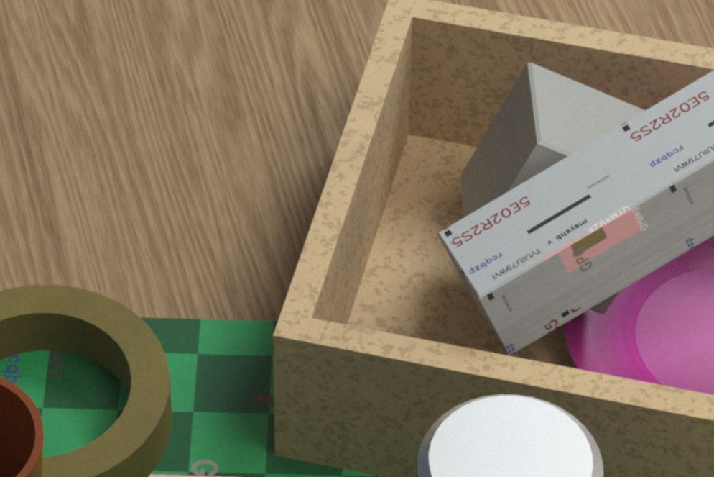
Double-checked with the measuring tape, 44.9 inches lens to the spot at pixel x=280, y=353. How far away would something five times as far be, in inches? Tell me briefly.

That comes to 224.5 inches.

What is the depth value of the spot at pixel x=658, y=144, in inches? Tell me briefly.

The camera is 45 inches from the spot at pixel x=658, y=144.

